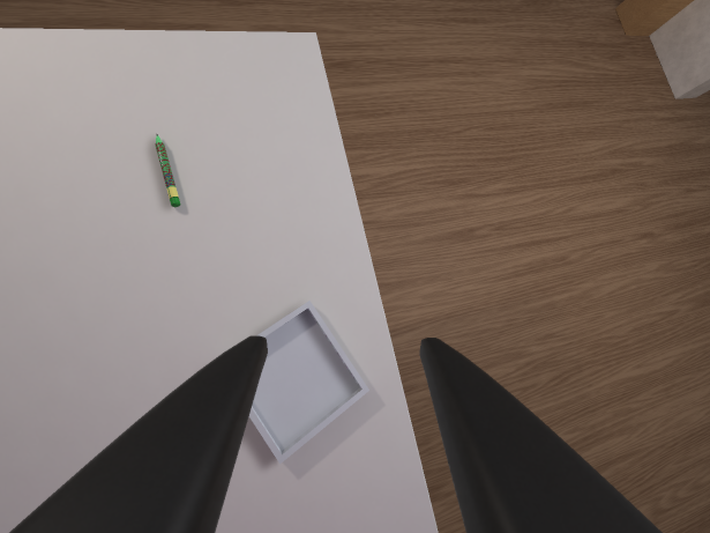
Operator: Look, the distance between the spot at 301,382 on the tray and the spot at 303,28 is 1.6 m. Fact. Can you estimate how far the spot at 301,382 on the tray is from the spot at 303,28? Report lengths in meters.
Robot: 1.6 m
